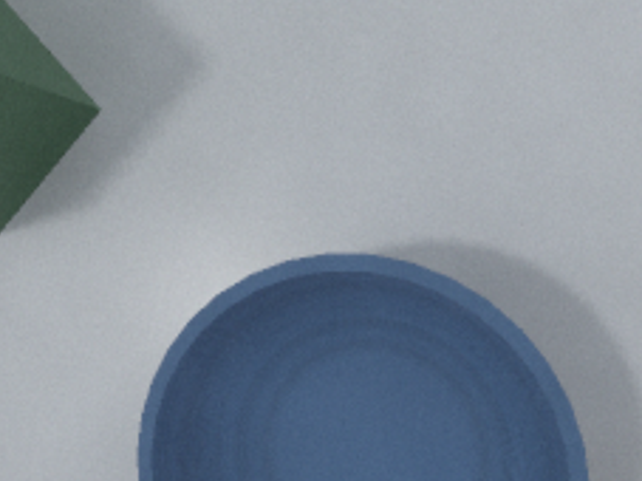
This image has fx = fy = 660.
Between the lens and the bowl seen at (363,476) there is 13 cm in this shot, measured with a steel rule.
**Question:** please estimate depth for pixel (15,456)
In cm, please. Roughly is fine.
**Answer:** Approximately 16 cm

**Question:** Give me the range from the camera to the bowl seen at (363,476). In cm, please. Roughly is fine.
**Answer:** 13 cm

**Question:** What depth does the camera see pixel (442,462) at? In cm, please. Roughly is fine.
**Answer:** Approximately 13 cm

